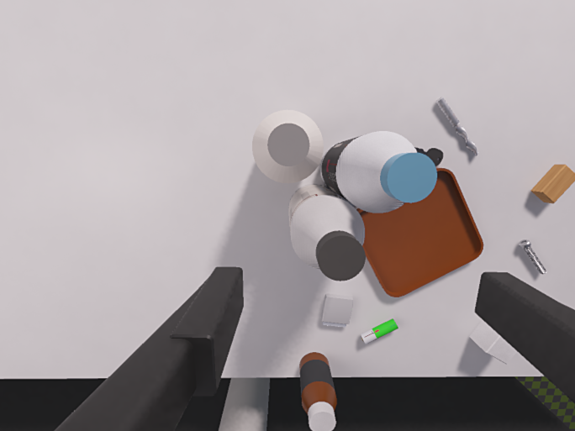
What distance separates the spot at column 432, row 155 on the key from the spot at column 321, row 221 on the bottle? 22.3 centimeters
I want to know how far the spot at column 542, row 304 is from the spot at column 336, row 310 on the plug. 30.6 centimeters
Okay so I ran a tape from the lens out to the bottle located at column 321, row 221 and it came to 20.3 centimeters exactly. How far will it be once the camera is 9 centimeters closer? 11.3 centimeters
